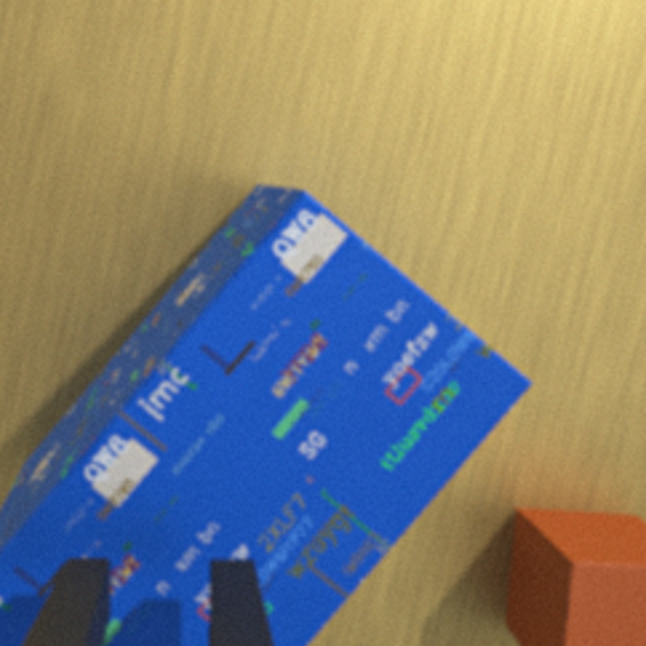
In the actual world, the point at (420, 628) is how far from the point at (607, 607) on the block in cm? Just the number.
5.6
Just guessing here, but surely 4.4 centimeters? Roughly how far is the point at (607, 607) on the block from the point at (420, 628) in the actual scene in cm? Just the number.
5.6
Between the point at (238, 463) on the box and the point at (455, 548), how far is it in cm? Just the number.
12.5
